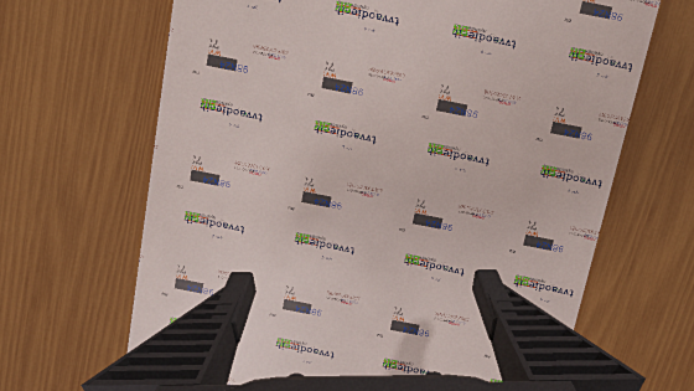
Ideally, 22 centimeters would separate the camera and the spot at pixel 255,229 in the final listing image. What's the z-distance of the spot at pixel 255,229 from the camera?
About 19 centimeters.

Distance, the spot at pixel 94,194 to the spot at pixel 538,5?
About 21.9 centimeters.

